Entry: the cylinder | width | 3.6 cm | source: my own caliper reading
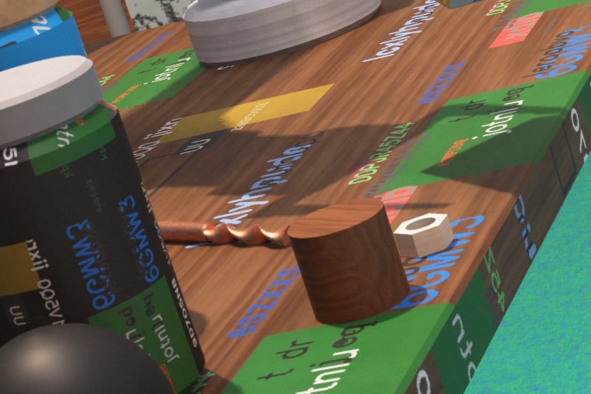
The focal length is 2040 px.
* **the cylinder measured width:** 3.6 cm
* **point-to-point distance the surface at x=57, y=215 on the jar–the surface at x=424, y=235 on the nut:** 16.5 cm
